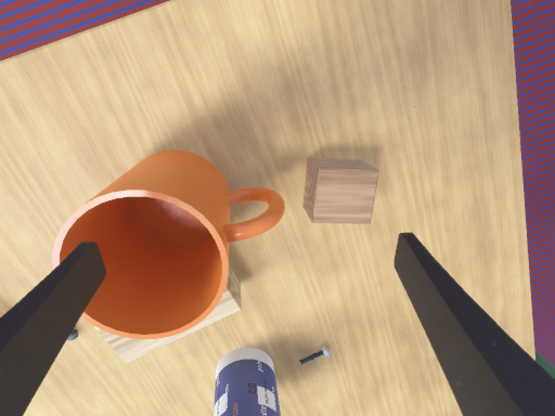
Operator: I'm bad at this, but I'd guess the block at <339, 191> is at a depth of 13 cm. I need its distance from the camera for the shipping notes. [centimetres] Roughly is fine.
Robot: 24 cm.
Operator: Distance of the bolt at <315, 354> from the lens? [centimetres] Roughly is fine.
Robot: 32 cm.
